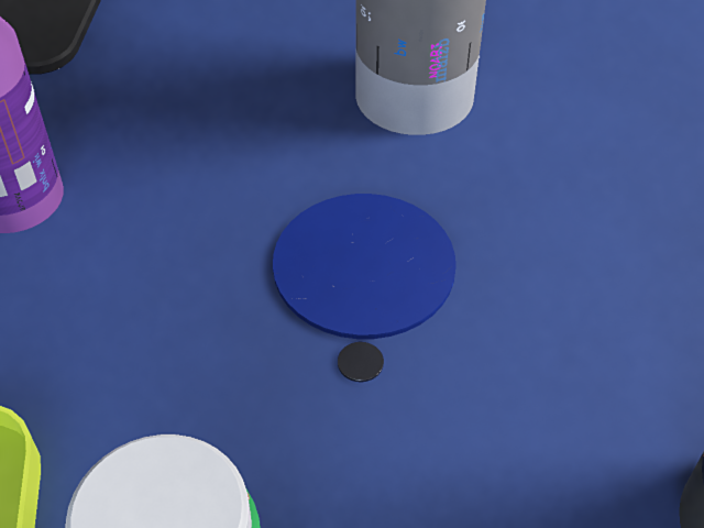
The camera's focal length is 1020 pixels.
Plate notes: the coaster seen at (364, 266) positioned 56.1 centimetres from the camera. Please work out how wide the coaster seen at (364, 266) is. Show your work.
Distance = 56.1 cm (your figure)
Edges: (273, 266), (455, 266)
Size in pixels = 455 − 273 = 182 px
Real size = distance × size in pixels ÷ focal length = 56.1 × 182 ÷ 1020 = 10.0 cm
